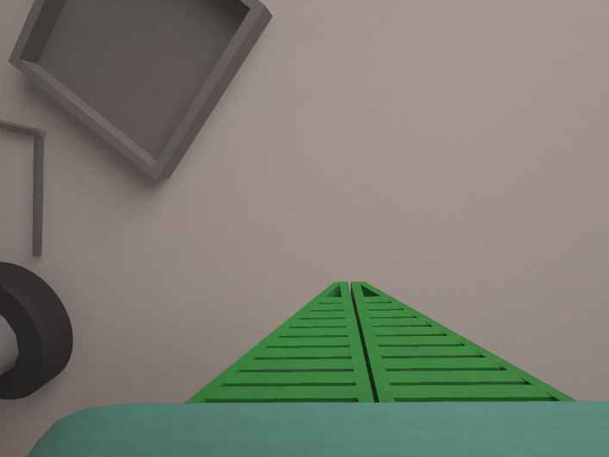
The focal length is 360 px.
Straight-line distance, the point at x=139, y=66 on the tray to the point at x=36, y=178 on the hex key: 93 millimetres.
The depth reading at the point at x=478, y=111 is 171 millimetres.
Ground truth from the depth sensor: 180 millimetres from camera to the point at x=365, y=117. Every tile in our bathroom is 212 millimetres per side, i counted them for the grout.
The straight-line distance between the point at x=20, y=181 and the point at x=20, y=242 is 39 millimetres.
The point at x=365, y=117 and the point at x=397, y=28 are 41 millimetres apart.
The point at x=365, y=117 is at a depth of 180 millimetres.
